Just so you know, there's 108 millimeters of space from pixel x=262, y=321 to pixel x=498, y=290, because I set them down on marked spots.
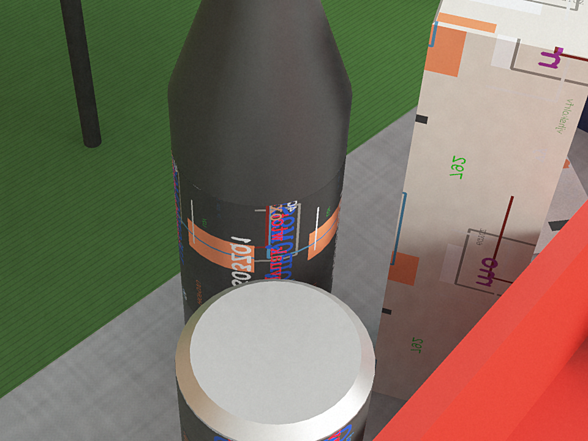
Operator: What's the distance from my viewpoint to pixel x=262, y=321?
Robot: 265 millimeters
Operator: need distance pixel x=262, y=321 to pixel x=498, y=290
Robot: 108 millimeters
